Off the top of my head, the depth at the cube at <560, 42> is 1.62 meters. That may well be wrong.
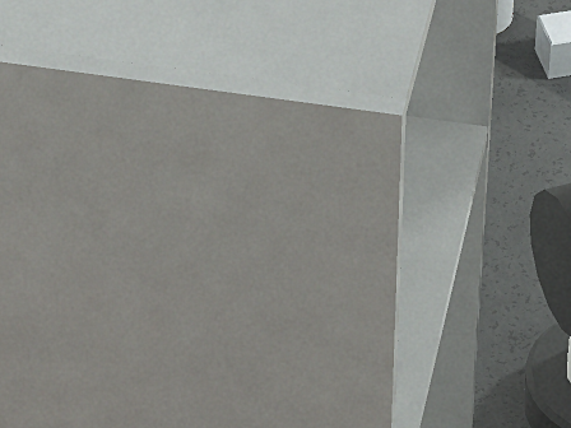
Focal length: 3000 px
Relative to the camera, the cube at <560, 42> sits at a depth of 2.23 meters.
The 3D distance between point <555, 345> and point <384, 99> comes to 0.71 meters.
